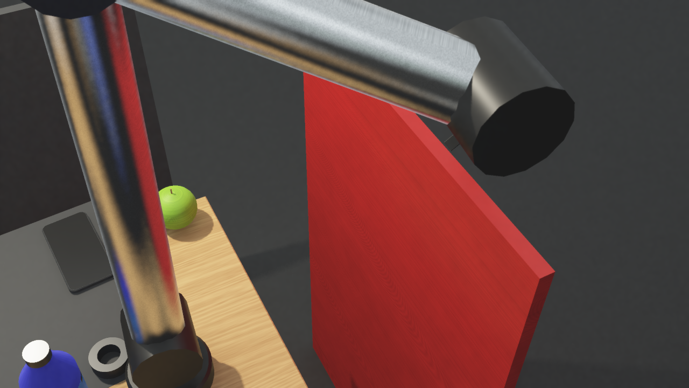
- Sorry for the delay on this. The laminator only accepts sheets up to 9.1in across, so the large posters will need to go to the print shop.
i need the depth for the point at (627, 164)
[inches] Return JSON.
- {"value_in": 89.3}
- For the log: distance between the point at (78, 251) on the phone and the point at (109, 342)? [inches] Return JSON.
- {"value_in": 7.6}
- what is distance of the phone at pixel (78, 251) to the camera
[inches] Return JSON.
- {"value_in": 47}
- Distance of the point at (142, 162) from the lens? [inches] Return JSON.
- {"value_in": 28.9}
